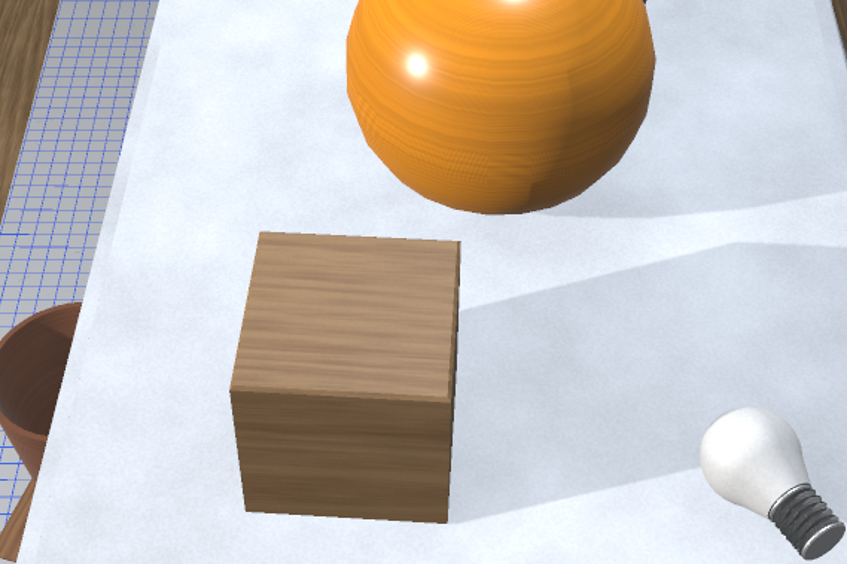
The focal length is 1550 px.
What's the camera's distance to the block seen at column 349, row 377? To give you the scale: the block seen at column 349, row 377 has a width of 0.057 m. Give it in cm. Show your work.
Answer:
Actual span ≈ 5.7 cm, as given
Edge pixels: (234, 369), (455, 382)
Span in pixels = sqrt((455 - 234)^2 + (382 - 369)^2) = 221 px
Distance from the camera = focal length * actual span / span in pixels = 1550 * 5.7 / 221 = 40.0 cm
